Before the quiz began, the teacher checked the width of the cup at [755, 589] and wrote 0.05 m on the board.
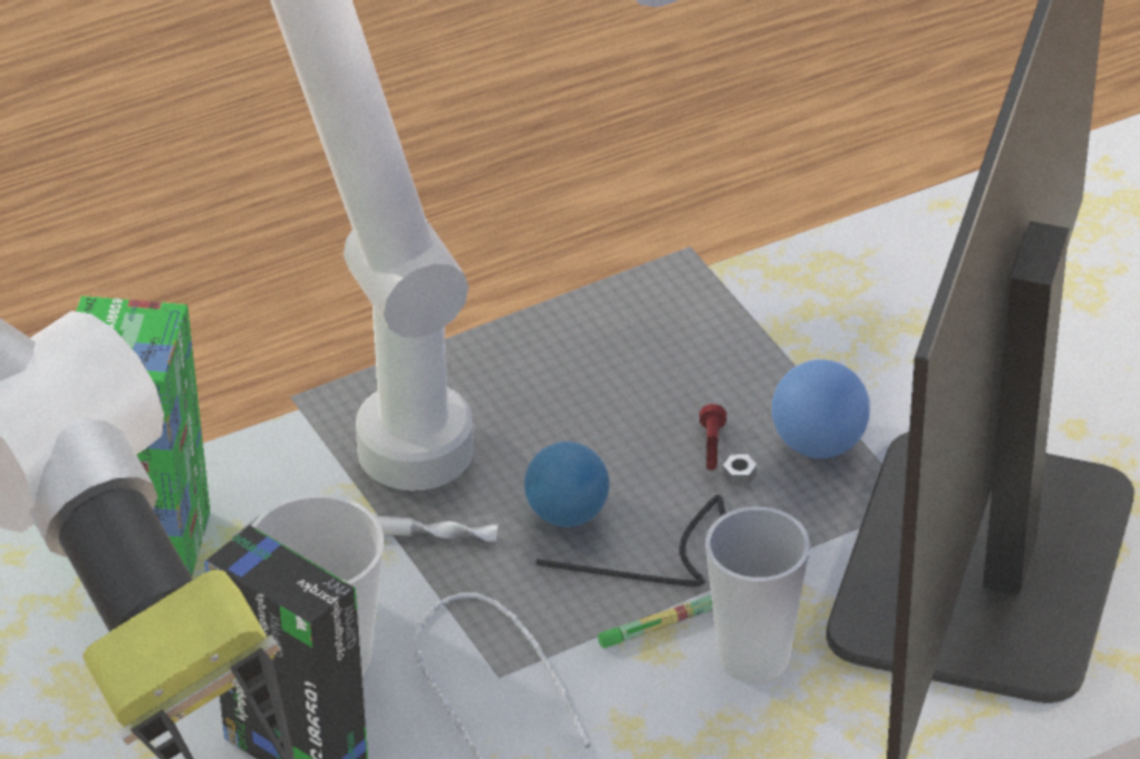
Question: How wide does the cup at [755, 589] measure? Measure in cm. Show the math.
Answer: Real size = 5.0 cm, as given
So the width is 5.0 cm.
